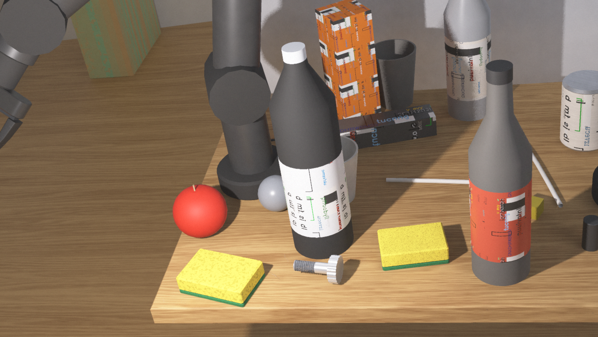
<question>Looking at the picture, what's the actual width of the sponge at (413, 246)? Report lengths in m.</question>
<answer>0.06</answer>
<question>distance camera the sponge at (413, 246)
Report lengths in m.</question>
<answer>1.103</answer>
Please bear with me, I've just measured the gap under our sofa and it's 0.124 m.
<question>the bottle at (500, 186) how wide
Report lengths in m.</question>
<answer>0.074</answer>
